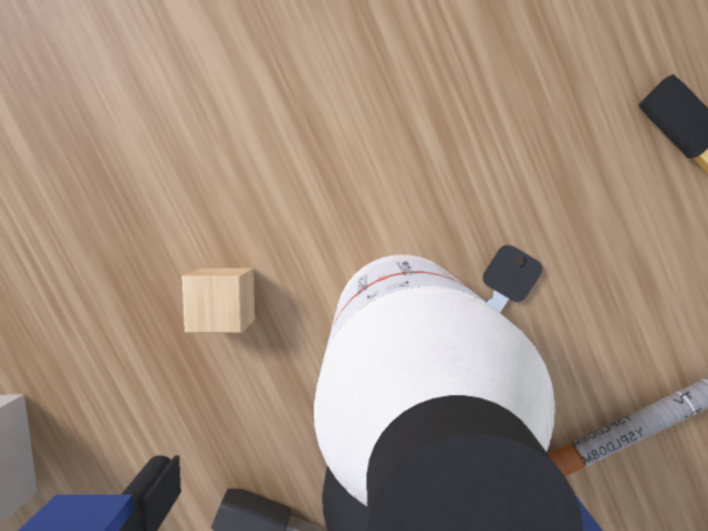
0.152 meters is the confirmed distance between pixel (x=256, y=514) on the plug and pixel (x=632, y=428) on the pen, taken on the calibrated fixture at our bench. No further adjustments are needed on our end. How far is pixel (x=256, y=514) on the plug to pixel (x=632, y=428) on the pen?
0.152 meters

